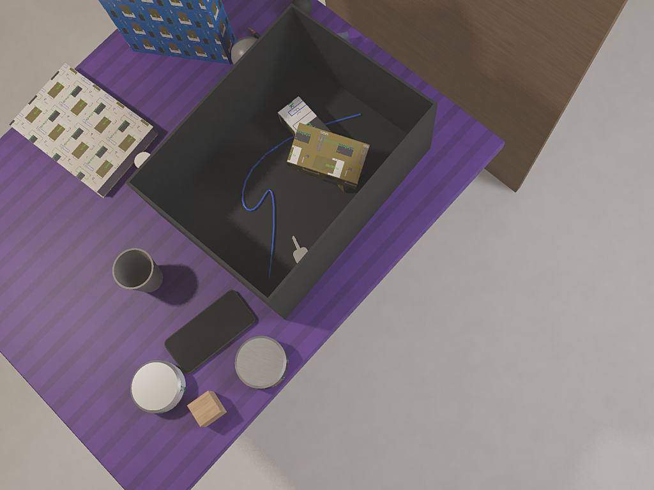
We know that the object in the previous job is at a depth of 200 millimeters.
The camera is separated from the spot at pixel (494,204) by 1937 millimeters.
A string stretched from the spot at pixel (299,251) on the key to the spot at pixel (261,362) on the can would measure 203 millimeters.
